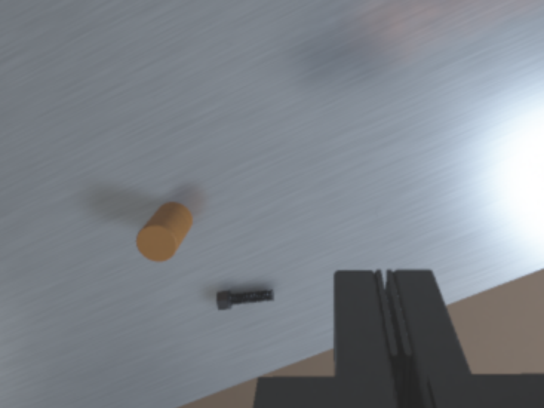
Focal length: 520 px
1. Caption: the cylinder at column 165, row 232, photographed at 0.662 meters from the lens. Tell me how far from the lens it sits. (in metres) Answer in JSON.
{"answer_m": 0.662}
